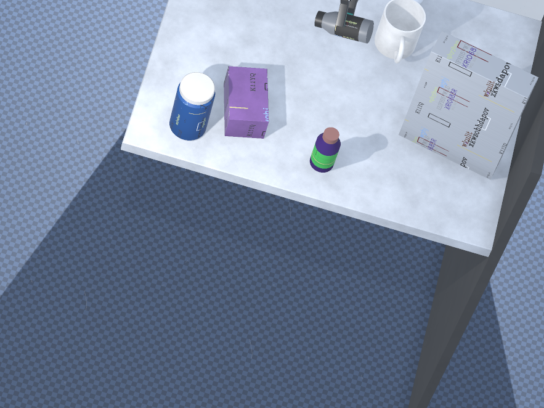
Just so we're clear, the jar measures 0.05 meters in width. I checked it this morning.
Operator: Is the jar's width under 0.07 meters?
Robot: yes
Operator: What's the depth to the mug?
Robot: approx. 3.65 meters
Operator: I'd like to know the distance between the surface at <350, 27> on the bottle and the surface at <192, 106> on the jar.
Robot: approx. 0.25 meters
